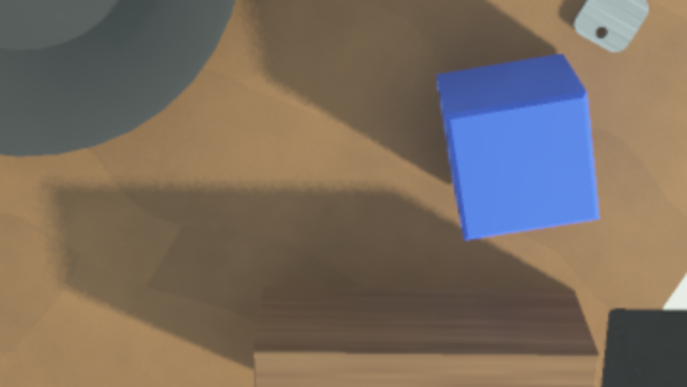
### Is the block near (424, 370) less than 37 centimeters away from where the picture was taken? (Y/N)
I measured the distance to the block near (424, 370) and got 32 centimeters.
Y

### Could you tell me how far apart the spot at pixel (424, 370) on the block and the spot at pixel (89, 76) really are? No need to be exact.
13 centimeters

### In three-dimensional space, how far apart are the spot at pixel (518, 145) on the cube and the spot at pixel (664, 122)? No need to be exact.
6 centimeters

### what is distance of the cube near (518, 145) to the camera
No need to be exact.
29 centimeters

